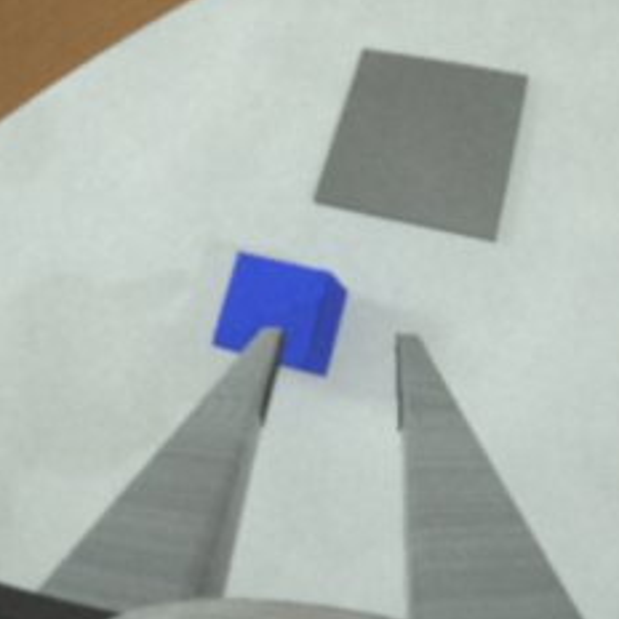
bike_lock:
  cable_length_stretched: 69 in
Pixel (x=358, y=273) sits 10.7 in from the camera.
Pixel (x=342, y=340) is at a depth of 10.6 in.
